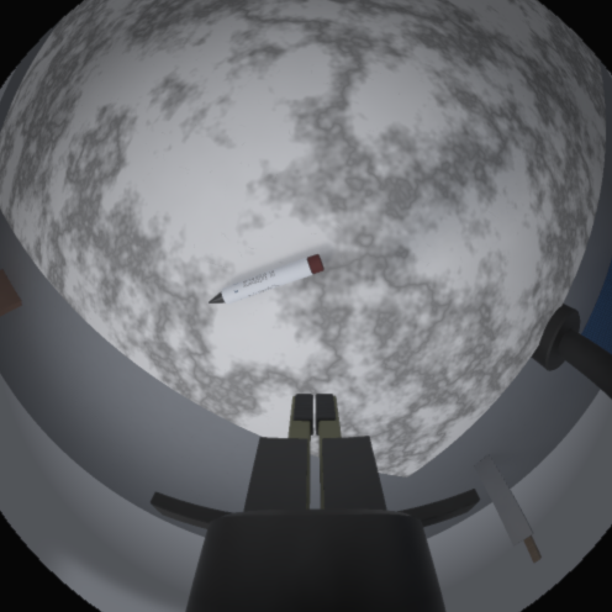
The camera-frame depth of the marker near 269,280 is 15.3 centimetres.
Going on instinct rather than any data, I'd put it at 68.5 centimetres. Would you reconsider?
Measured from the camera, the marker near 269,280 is 15.3 centimetres away.
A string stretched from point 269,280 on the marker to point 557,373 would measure 215.4 centimetres.
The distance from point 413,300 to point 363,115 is 14.5 centimetres.
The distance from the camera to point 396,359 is 18.7 centimetres.
